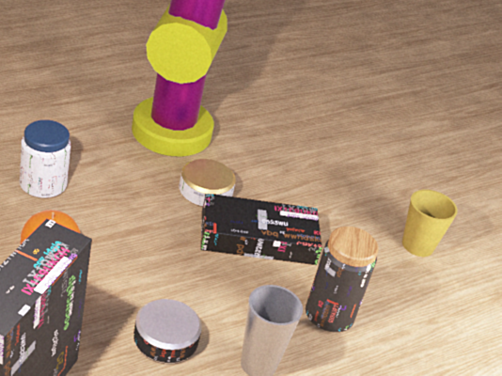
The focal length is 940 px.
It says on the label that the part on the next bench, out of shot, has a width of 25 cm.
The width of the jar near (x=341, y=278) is 7 cm.
